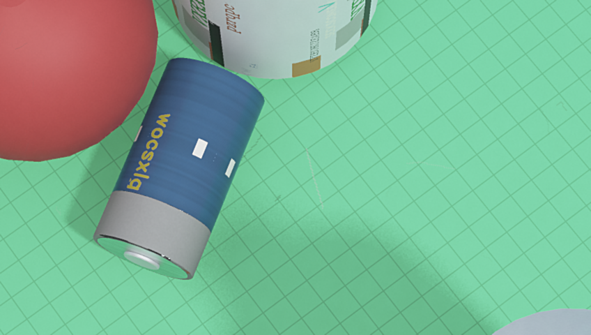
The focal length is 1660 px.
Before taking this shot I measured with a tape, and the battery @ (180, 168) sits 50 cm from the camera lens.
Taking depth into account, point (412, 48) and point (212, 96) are 8 cm apart.
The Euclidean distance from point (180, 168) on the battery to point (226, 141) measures 2 cm.
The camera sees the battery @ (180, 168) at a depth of 50 cm.
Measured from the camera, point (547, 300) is 52 cm away.
